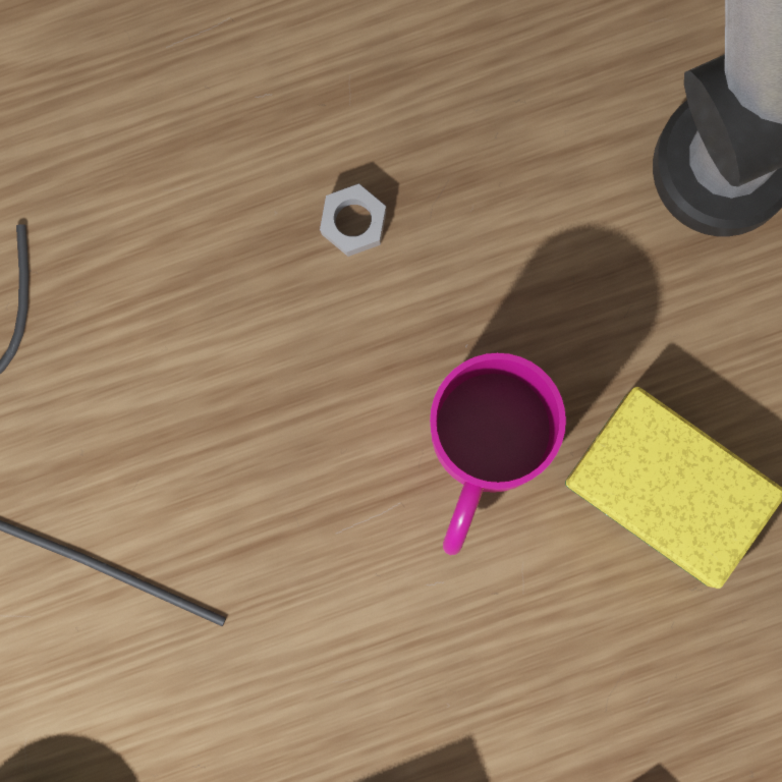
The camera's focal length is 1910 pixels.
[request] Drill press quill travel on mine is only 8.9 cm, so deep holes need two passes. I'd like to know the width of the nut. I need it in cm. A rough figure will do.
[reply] around 3 cm
